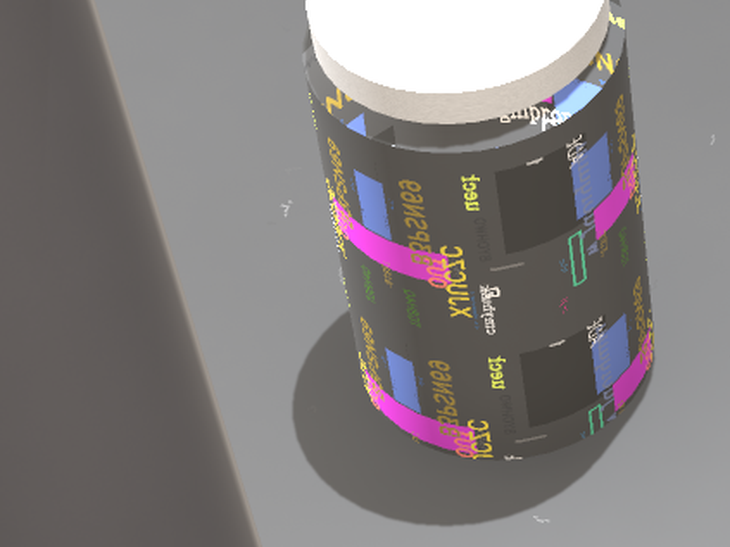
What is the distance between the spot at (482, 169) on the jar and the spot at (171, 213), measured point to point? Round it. 0.2 metres
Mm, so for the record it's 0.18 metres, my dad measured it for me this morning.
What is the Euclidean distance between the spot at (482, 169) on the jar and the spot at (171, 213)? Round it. 0.18 metres
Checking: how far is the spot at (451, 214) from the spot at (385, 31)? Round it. 0.05 metres
